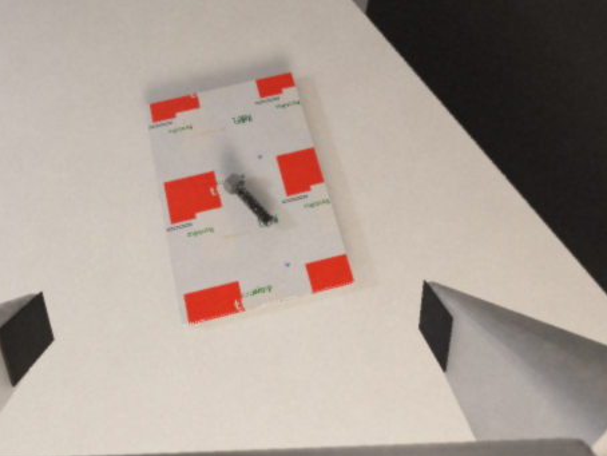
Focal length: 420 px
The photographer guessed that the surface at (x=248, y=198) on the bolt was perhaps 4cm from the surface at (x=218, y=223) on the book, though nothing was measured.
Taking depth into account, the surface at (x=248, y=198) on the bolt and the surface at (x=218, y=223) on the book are 3cm apart.
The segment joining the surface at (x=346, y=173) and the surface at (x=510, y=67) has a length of 49cm.
